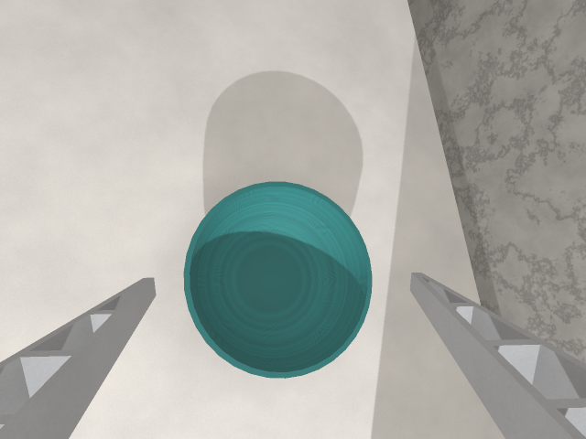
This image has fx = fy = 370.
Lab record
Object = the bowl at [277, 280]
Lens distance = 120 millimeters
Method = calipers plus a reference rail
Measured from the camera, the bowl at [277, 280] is 120 millimeters away.
